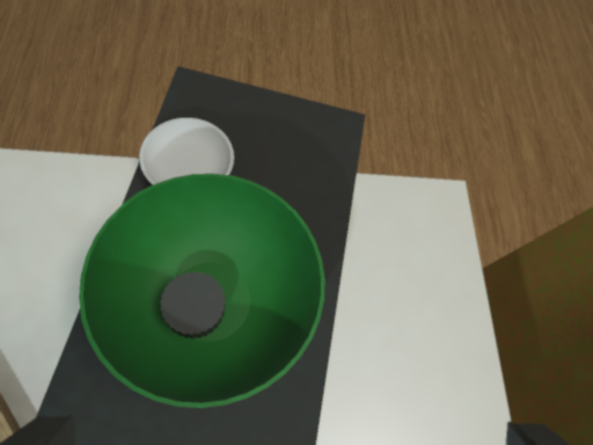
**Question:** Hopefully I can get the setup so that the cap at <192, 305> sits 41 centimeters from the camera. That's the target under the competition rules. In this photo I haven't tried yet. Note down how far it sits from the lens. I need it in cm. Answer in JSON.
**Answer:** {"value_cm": 37.2}

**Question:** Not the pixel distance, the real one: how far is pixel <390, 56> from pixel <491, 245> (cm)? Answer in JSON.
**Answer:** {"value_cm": 77.8}

